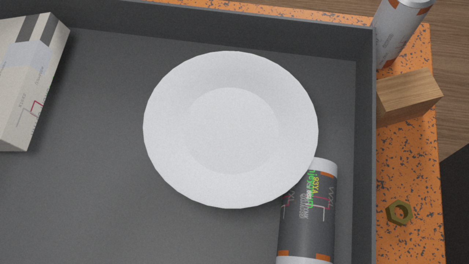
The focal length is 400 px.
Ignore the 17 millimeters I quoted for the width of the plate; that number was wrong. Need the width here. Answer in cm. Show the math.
Depth ≈ 44.6 cm
Edges: (143, 127), (318, 131)
Apparent size = √((318 - 143)² + (131 - 127)²) = 175 px
Physical size = depth · apparent size / focal length = 44.6 · 175 / 400 = 19.5 cm
